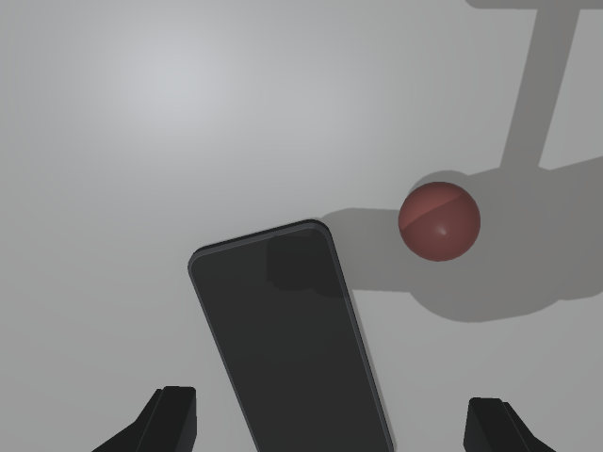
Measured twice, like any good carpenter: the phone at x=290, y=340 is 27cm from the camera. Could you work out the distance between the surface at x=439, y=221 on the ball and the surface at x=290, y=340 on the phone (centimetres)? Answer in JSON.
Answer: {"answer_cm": 9.5}
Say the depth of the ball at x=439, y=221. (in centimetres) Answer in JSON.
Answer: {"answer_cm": 22.1}
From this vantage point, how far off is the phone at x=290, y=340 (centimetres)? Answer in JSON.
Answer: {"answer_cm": 27}
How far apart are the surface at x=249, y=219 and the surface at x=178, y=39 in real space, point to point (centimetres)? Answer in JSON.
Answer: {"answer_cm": 8.4}
